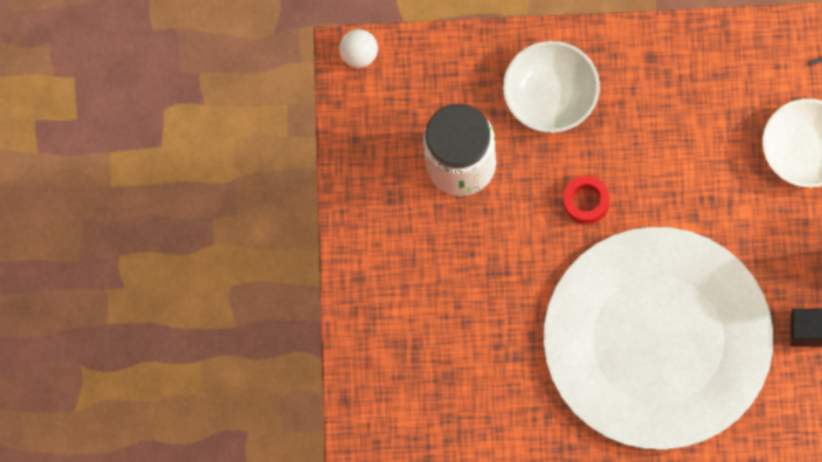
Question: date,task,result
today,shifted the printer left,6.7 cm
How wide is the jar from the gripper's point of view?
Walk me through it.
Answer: Depth ≈ 353.3 cm
Opposite edges: (425, 152), (494, 146)
Size in the image = sqrt((494 - 425)^2 + (152 - 146)^2) = 69 px
Focal length ≈ 3260 px
Real size = depth * size in the image / focal length = 353.3 * 69 / 3260 = 7.5 cm
